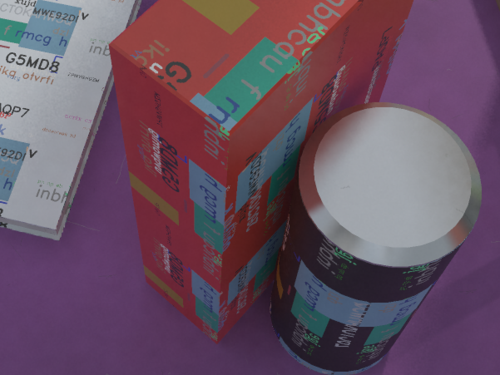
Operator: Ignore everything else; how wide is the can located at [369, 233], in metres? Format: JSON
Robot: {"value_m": 0.053}
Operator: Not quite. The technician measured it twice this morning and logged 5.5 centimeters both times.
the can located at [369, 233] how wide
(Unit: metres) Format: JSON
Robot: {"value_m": 0.055}
